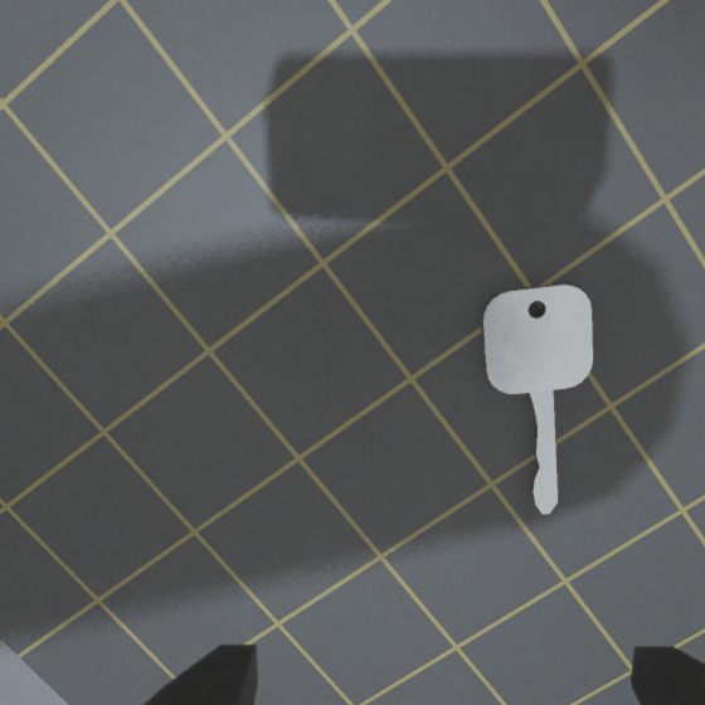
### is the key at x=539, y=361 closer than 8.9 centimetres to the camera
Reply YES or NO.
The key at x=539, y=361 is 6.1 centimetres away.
YES

